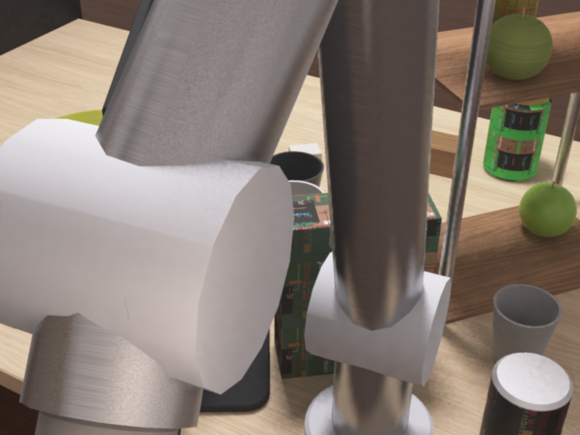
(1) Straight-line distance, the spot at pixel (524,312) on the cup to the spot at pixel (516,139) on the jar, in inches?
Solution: 14.1
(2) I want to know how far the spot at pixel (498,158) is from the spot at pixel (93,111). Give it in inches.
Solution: 25.4
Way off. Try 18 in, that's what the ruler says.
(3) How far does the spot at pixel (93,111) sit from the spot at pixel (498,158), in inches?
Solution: 18
